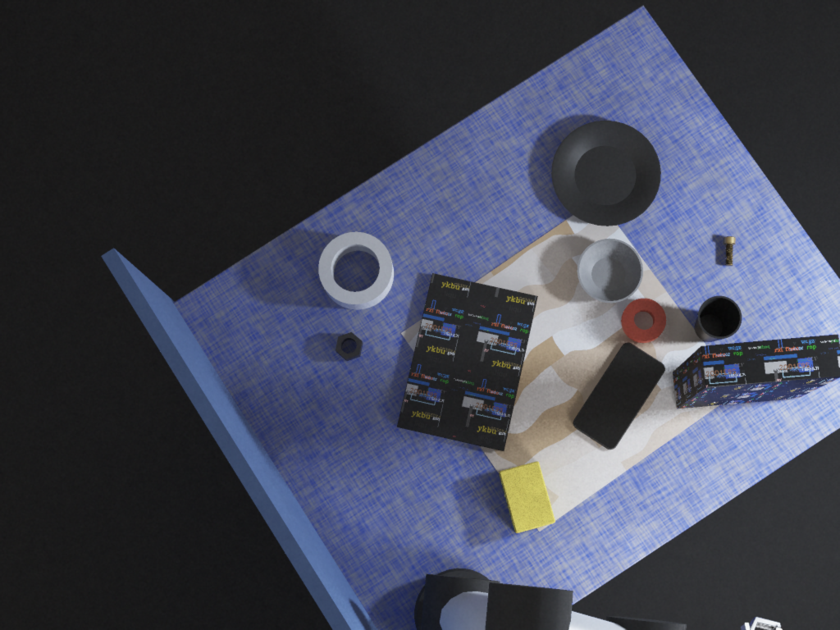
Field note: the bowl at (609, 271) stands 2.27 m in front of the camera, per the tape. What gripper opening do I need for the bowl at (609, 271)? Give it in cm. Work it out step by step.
Distance: about 227.0 cm (as stated)
Edges: (577, 270), (642, 270)
Size in pixels = 642 - 577 = 65 px
Focal length: about 1450 px
Real size = distance * size in pixels / focal length = 227.0 * 65 / 1450 = 10.2 cm
